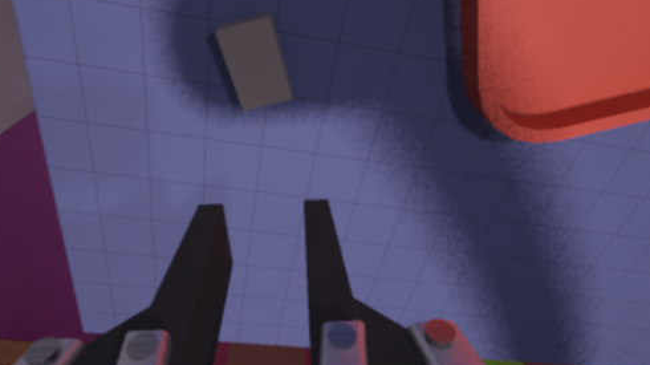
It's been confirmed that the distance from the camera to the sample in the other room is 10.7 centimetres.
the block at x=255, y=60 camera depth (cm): 15.5
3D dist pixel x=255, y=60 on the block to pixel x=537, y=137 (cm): 13
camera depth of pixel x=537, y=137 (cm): 18
